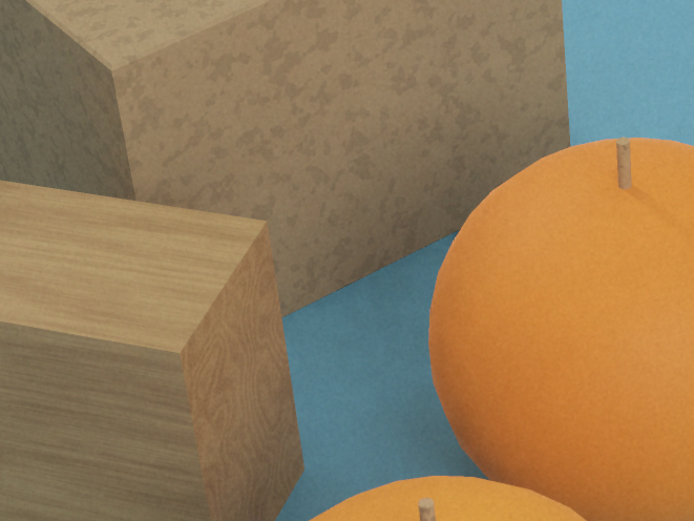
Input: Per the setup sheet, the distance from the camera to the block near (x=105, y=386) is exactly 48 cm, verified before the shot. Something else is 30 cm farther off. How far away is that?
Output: 78 cm
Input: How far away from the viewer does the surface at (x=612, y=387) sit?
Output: around 46 cm
